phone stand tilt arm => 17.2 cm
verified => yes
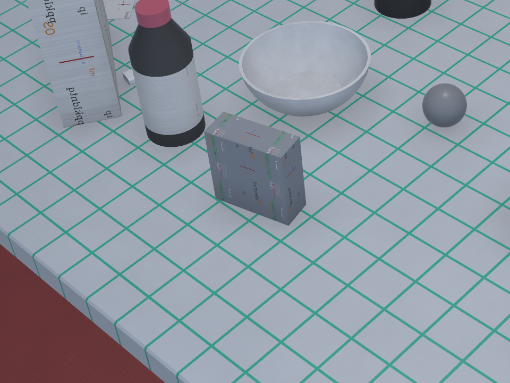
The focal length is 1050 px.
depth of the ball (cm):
93.1
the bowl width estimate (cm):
12
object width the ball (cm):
3.9
